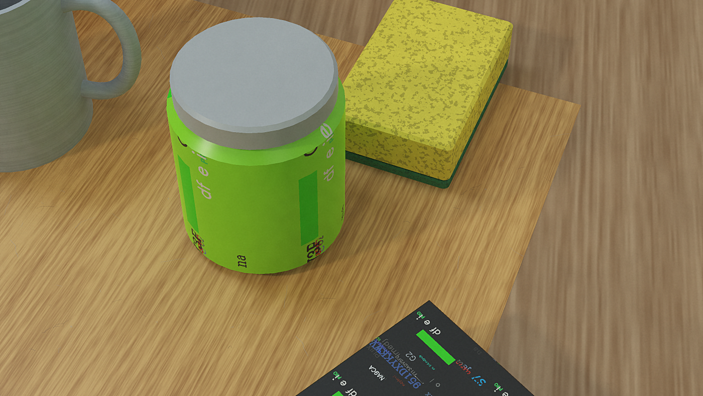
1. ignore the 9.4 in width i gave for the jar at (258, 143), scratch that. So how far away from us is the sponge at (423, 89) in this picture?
Around 25.6 in.
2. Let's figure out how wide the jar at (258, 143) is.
Something like 3.3 in.
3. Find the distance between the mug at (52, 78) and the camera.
The depth is 24.5 in.
